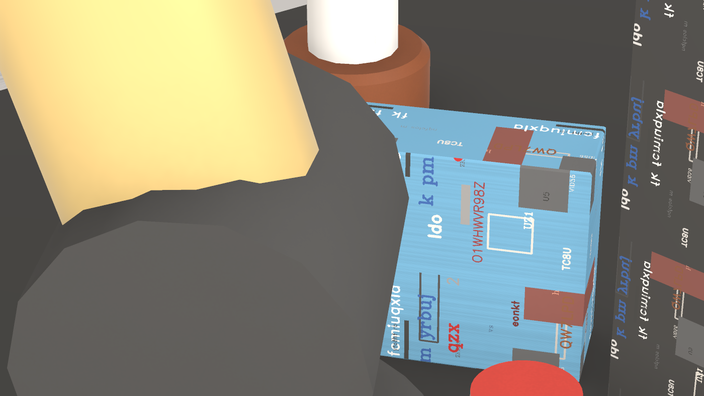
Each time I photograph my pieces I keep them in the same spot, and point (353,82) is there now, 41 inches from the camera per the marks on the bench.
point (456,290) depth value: 33 inches
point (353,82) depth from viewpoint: 41 inches
